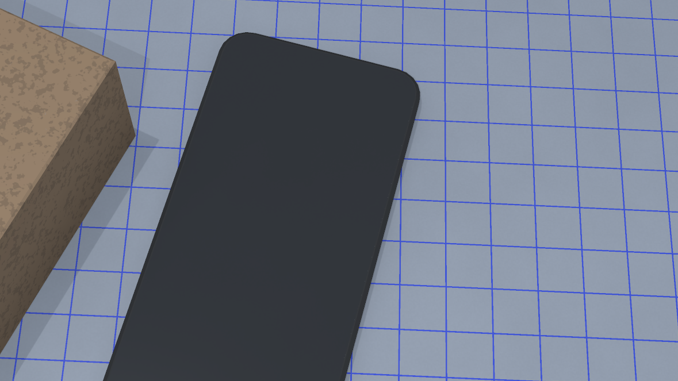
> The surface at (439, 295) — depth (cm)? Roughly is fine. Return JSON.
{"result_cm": 41}
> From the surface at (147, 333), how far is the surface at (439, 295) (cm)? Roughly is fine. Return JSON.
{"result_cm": 10}
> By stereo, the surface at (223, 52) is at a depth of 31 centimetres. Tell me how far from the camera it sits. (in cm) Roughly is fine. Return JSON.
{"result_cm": 31}
